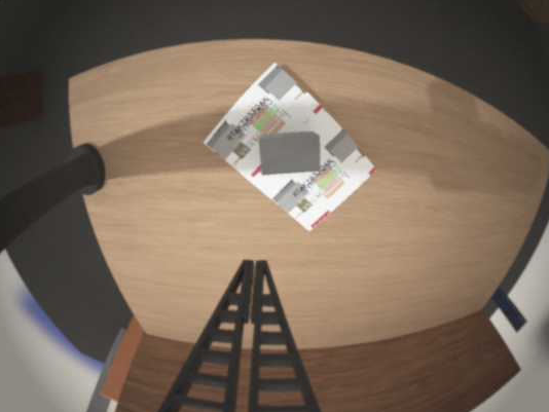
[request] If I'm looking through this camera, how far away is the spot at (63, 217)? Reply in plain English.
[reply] 49.9 in, roughly.
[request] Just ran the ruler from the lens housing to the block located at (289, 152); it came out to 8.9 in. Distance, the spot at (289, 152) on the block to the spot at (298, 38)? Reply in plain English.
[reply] Straight line: 39.9 in.
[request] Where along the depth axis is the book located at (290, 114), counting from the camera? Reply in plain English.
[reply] 9.8 in.
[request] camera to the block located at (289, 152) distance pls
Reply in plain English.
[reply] 8.9 in from the camera.
